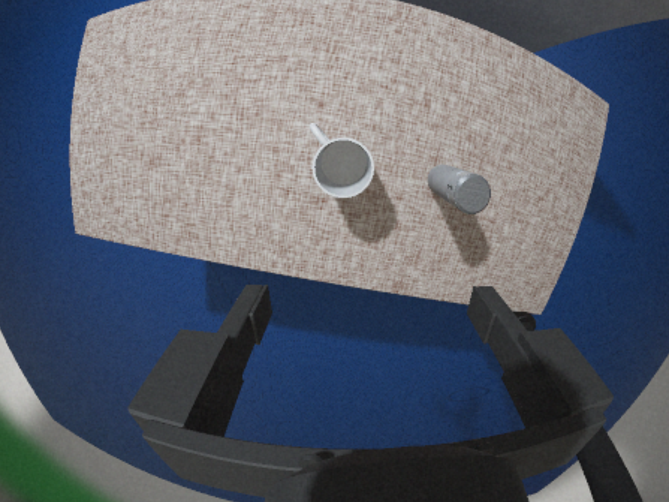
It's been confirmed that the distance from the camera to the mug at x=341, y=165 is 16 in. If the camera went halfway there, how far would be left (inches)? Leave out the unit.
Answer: 8
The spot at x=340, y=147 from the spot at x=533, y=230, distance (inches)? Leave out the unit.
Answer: 14.5
